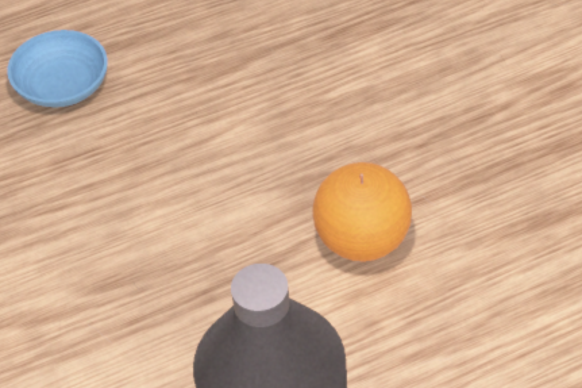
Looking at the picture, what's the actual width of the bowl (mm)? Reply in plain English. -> The bowl has a width of 86 millimetres.
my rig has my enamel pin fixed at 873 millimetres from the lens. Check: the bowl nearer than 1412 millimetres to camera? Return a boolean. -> true
